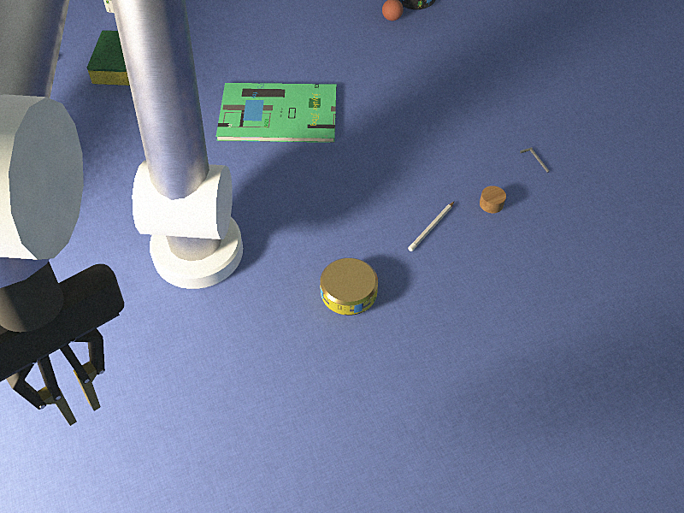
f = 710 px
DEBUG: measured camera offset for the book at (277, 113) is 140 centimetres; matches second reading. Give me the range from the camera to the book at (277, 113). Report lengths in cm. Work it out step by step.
Distance = 140.0 cm (from the question)
There's nothing to calculate: the depth is 140.0 cm.
